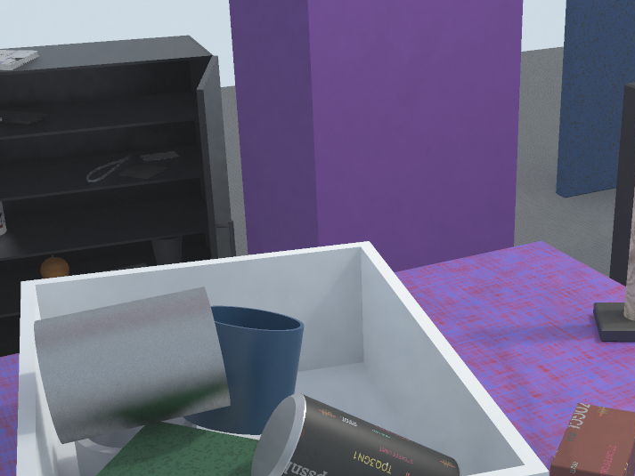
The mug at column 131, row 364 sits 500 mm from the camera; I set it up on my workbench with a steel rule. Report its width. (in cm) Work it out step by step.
Distance ≈ 50.0 cm (from the question)
Endpoints: (42, 383), (219, 344)
Size in pixels = √((219 − 42)² + (383 − 344)²) = 181 px
Focal length ≈ 1080 px
True size = distance × size in pixels ÷ focal length = 50.0 × 181 ÷ 1080 = 8.4 cm
